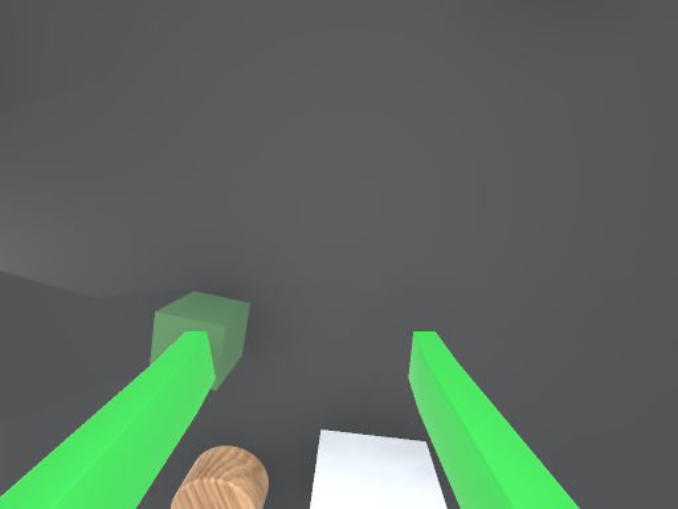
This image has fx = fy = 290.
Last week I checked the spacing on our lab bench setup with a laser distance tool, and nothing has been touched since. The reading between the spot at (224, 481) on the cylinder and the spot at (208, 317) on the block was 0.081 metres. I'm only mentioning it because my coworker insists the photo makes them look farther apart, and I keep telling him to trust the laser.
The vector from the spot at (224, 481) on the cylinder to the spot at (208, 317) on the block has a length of 0.081 metres.
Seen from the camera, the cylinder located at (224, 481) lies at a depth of 0.133 metres.
